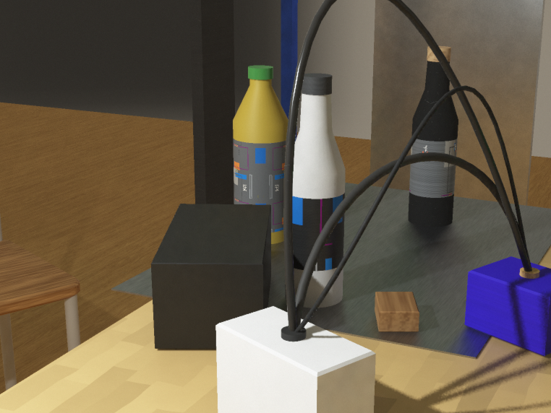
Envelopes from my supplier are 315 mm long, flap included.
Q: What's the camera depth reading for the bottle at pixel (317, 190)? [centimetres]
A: Around 88.8 cm.
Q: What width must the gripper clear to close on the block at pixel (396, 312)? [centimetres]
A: roughly 4.2 cm
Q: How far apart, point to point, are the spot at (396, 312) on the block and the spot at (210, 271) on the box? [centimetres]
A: My estimate is 18.3 cm.
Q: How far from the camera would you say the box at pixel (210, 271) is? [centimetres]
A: About 80.2 cm from the camera.
